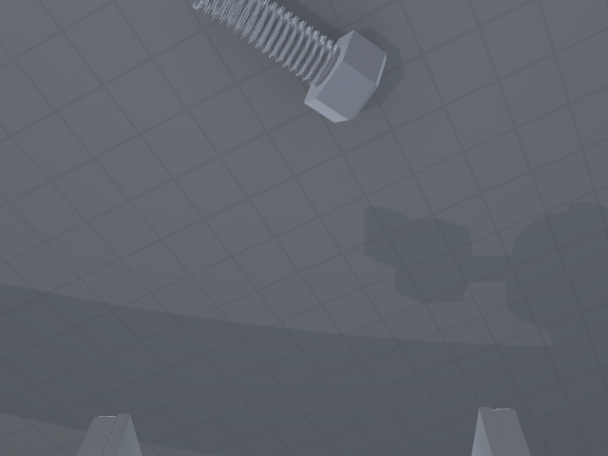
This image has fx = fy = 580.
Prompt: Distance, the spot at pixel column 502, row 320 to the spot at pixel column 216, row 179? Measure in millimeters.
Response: 144

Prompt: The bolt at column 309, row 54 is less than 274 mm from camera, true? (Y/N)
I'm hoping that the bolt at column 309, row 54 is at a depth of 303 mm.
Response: Y

